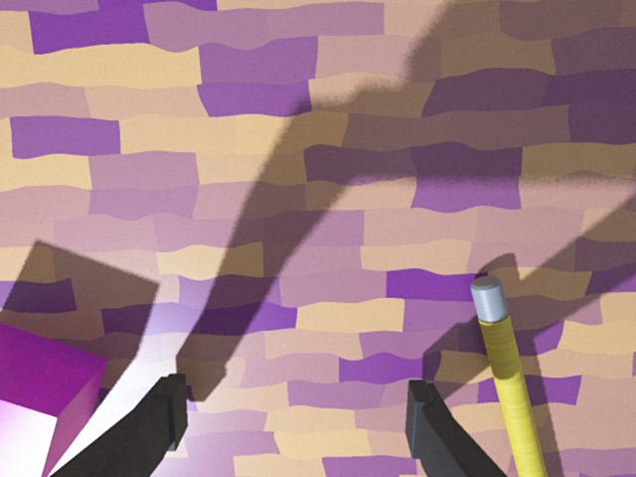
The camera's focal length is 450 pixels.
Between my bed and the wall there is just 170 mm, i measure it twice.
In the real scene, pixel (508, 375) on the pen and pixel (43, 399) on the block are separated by 160 mm, point to point.
